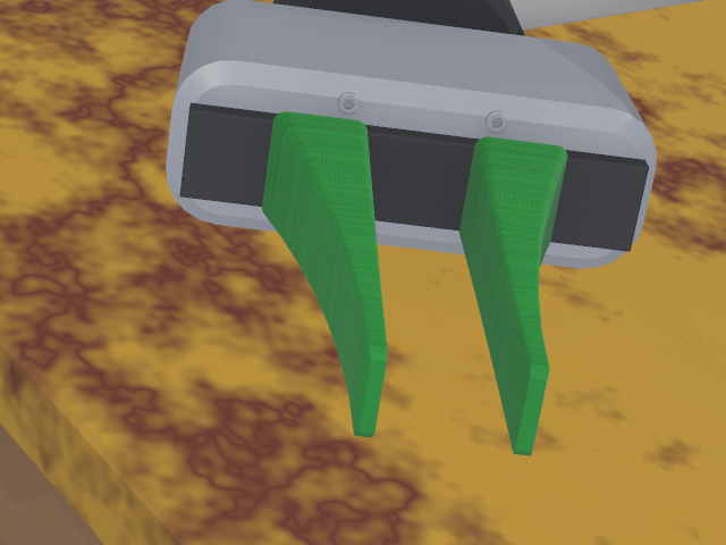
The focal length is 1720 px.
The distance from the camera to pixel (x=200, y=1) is 0.776 m.
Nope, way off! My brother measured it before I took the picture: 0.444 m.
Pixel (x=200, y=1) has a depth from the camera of 0.444 m.
